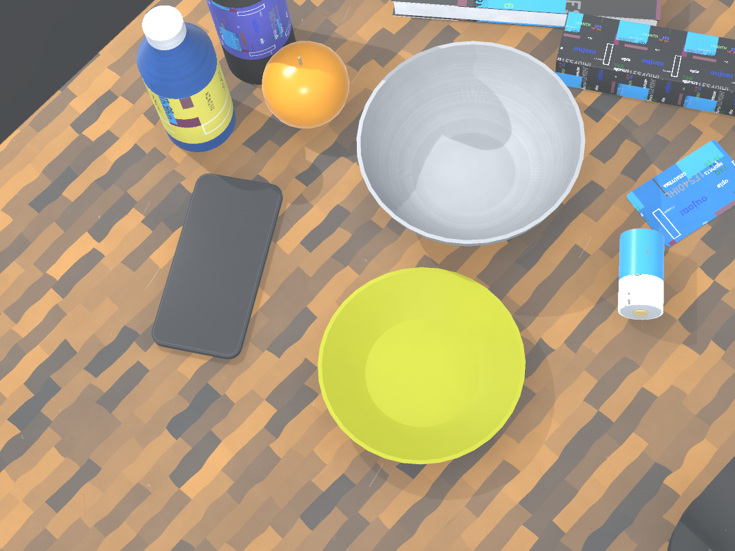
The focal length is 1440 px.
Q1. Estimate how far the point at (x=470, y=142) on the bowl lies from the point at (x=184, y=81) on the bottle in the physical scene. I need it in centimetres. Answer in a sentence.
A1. They're about 23.4 centimeters apart.

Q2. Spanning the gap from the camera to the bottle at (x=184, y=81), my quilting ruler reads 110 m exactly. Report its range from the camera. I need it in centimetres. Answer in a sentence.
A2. 110 m can't be right. It looks like about 106.9 centimeters.

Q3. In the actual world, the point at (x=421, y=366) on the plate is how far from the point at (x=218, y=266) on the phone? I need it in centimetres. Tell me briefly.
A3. Roughly 17.9 centimeters in a straight line.

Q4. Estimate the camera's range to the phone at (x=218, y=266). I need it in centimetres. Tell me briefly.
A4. Roughly 111.8 centimeters from the viewpoint.

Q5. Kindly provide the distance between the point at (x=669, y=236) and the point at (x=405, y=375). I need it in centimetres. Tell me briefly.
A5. Estimated: 23 centimeters.

